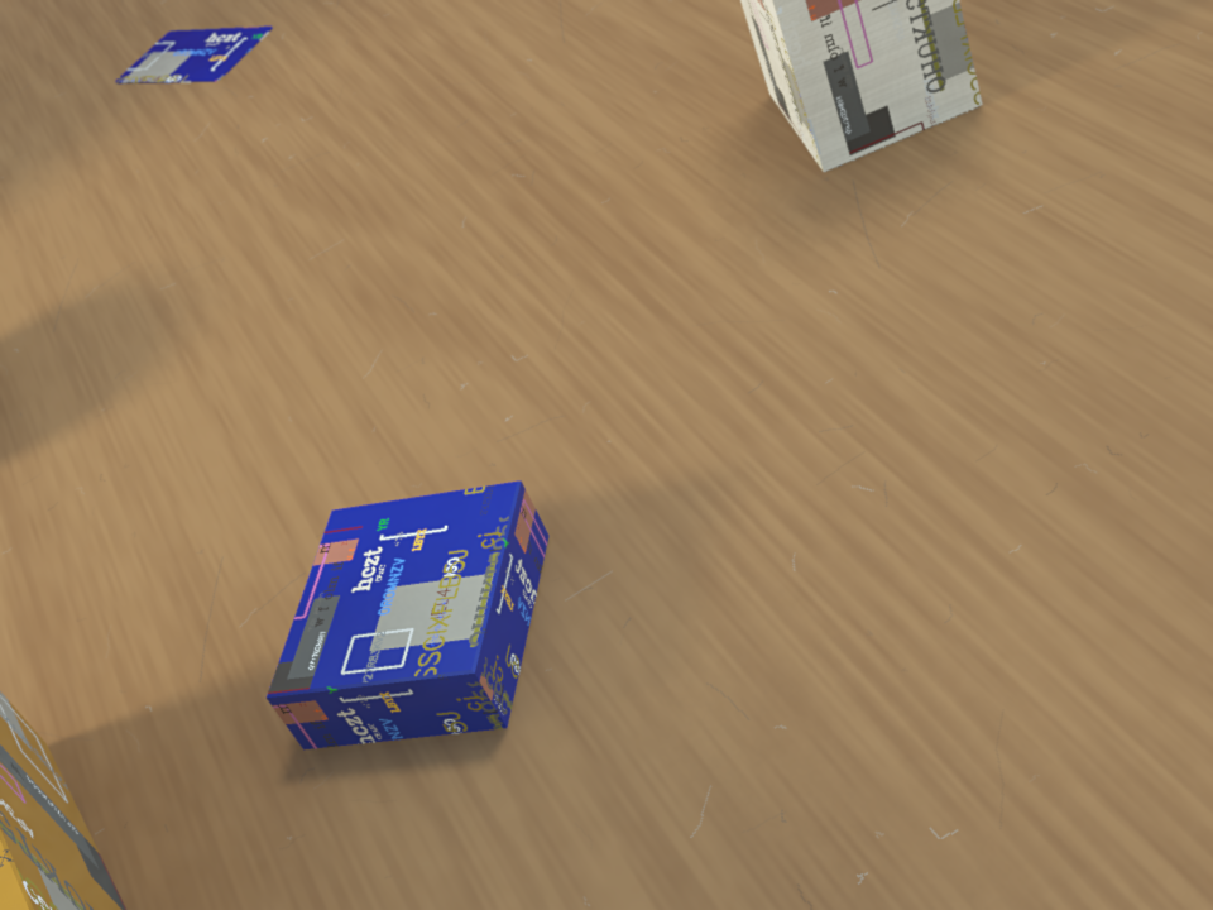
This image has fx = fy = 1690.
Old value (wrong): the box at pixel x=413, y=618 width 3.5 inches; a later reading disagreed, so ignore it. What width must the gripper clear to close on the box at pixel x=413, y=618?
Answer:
around 3 inches
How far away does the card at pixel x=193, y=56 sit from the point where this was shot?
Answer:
around 37.8 inches
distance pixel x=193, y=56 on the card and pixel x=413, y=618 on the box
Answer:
around 21.8 inches
